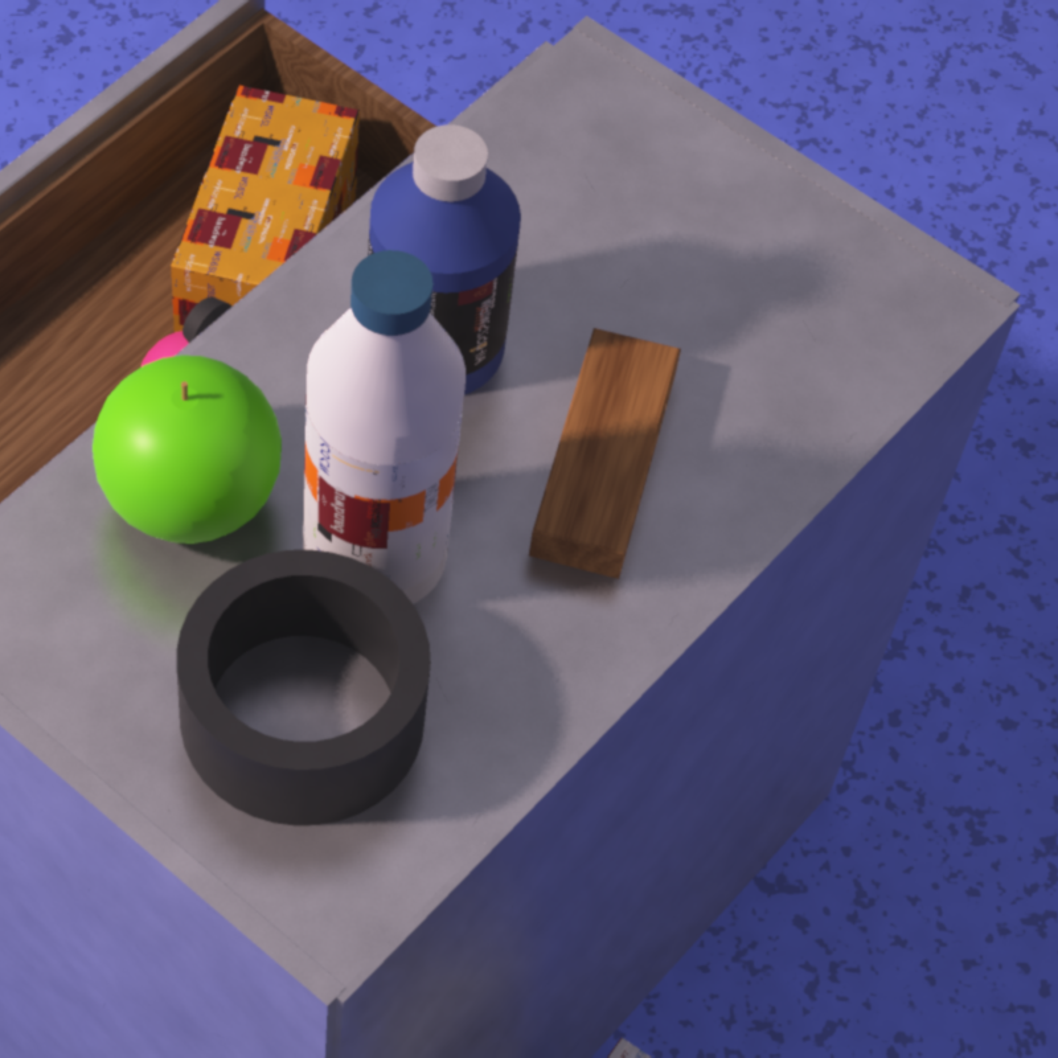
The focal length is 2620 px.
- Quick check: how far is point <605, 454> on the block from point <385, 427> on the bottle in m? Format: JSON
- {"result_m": 0.163}
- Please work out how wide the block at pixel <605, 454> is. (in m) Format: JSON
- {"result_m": 0.039}
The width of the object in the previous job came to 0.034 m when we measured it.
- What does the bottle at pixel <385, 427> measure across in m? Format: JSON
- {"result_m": 0.059}
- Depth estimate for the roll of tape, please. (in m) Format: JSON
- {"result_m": 1.077}
